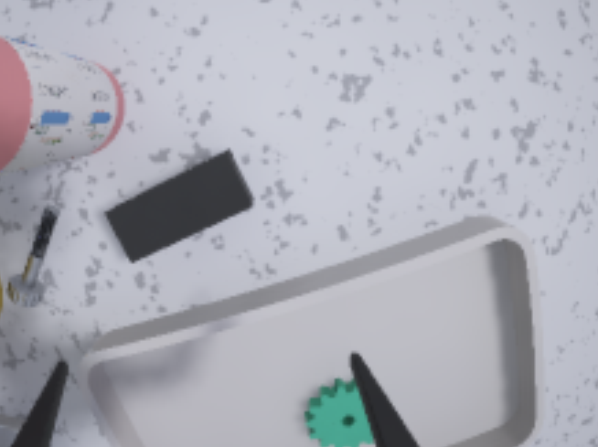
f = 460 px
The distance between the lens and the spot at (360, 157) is 25.5 cm.
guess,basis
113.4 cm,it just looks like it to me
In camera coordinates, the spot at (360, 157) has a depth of 25.5 cm.
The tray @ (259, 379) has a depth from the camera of 27.9 cm.
